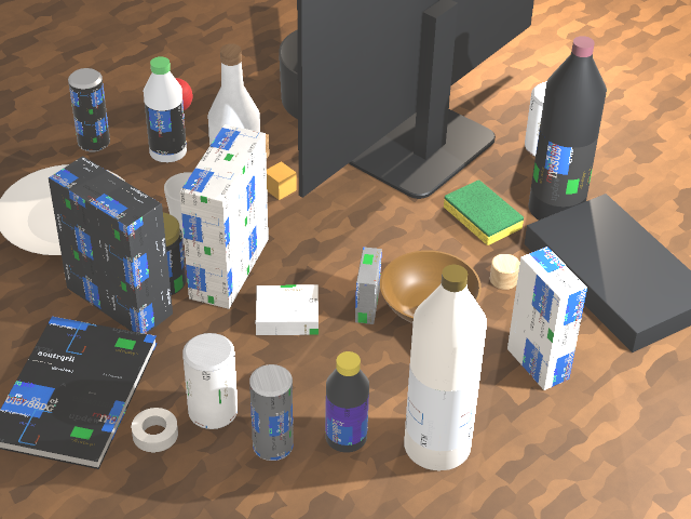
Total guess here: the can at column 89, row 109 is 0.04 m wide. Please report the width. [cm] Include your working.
Distance: about 215.5 cm
Endpoints: (73, 111), (105, 107)
Apparent size = sqrt((105 - 73)^2 + (111 - 107)^2) = 32 px
Focal length: about 1350 px
Real size = distance * apparent size / focal length = 215.5 * 32 / 1350 = 5.1 cm
